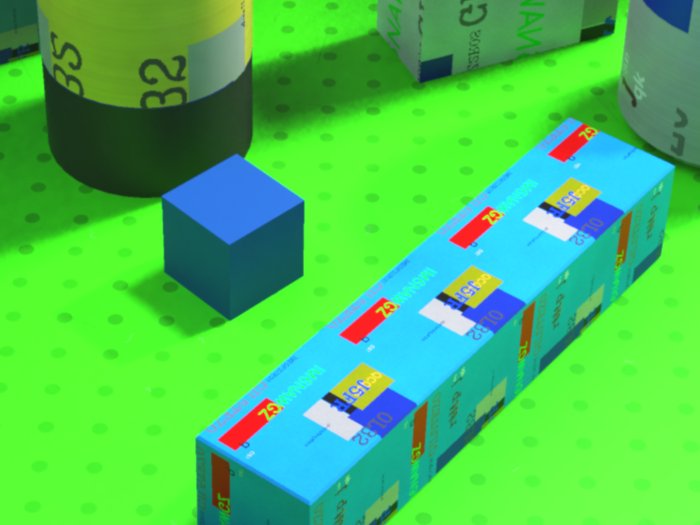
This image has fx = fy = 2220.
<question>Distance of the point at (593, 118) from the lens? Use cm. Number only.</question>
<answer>84.3</answer>
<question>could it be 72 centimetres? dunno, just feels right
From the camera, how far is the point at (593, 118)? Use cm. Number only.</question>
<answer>84.3</answer>
